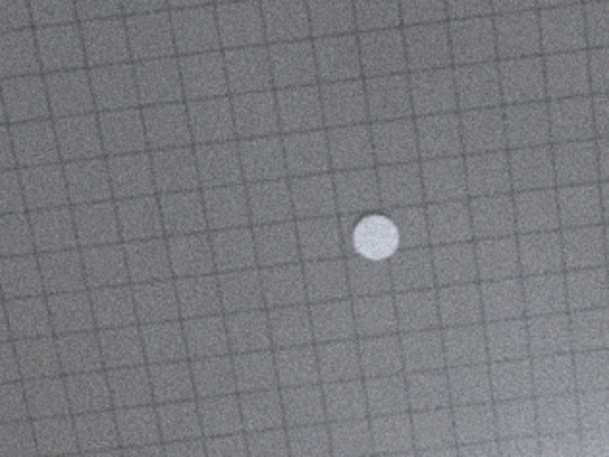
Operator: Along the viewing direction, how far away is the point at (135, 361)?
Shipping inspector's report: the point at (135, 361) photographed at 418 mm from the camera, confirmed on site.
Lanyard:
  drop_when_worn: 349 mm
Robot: 418 mm
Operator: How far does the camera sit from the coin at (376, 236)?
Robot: 385 mm
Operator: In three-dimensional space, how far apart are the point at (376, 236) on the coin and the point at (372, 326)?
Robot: 46 mm
